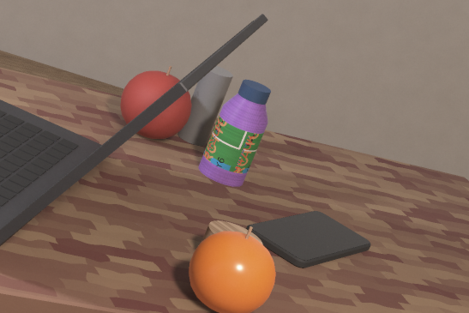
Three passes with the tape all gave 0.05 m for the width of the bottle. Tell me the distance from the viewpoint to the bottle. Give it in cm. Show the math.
Physical size ≈ 5.0 cm (given)
Edges: (215, 123), (260, 141)
Size in pixels = √((260 - 215)² + (141 - 123)²) = 48 px
Focal length ≈ 1370 px
Depth = focal length · physical size / size in pixels = 1370 · 5.0 / 48 = 142.7 cm
